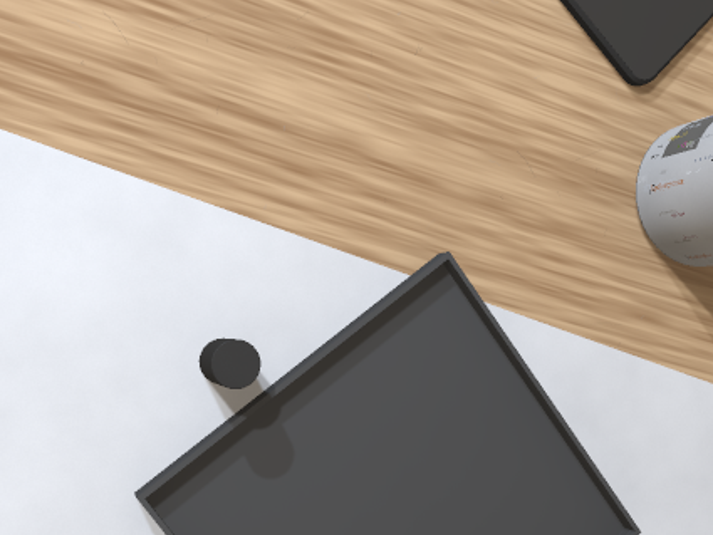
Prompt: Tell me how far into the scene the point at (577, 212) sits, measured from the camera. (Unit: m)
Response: Around 0.475m.

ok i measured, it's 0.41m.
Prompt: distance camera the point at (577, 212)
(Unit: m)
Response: 0.41m.

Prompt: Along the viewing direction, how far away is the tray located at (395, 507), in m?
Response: Around 0.372m.

